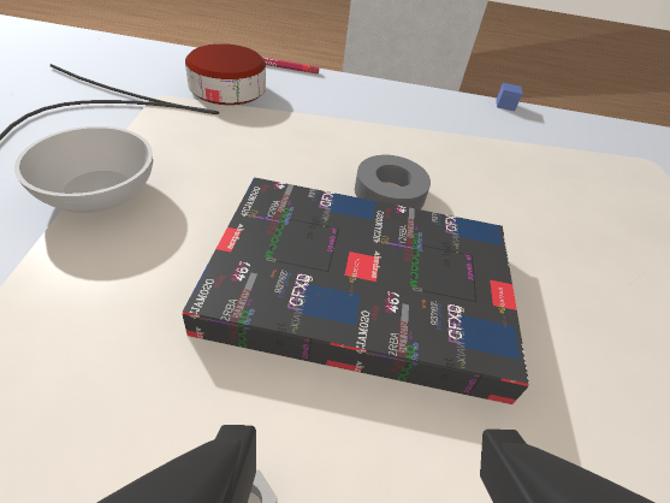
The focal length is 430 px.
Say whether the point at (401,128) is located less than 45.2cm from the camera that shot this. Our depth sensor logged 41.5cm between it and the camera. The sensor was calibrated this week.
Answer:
Yes.
